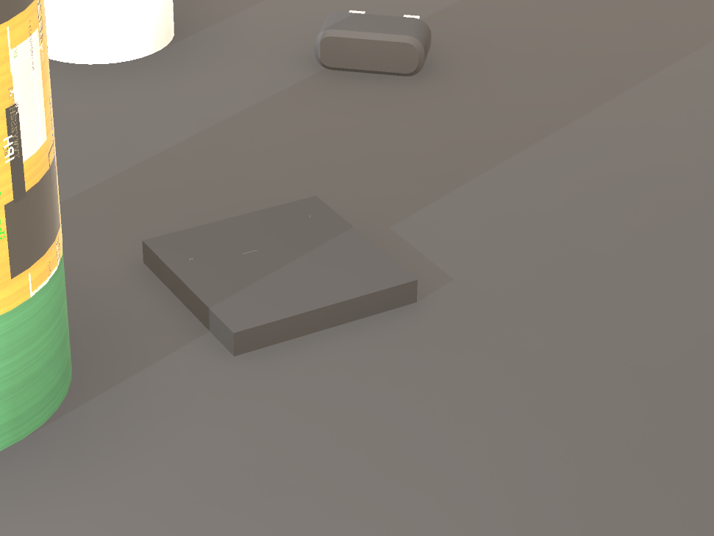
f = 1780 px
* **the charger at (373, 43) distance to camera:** 68 cm
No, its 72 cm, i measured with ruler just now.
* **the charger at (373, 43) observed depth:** 72 cm
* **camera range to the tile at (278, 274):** 57 cm
